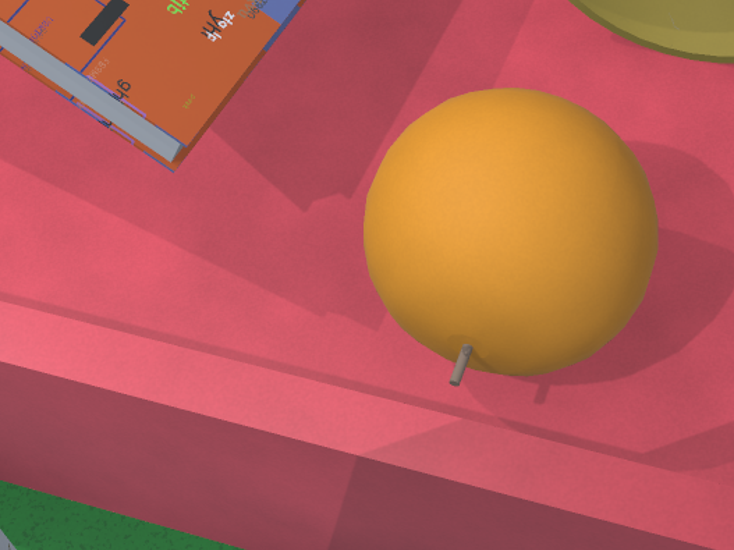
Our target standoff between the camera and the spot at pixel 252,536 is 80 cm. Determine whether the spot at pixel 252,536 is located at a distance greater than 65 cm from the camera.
No.
